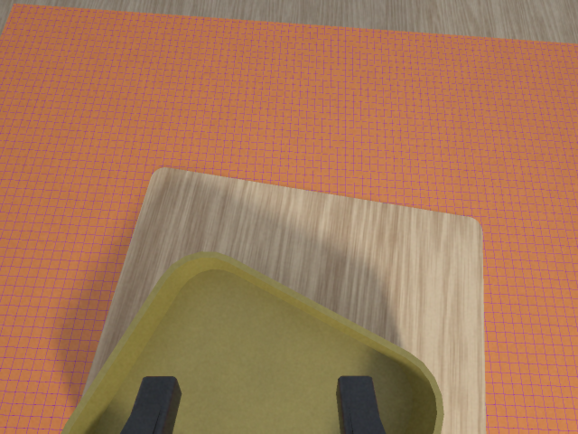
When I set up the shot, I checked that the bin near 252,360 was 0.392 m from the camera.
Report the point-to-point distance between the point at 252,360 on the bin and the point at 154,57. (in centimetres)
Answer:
42.9
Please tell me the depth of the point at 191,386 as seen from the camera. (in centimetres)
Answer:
38.1
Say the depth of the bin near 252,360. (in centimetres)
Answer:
39.2
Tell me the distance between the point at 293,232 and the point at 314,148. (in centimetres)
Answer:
11.9
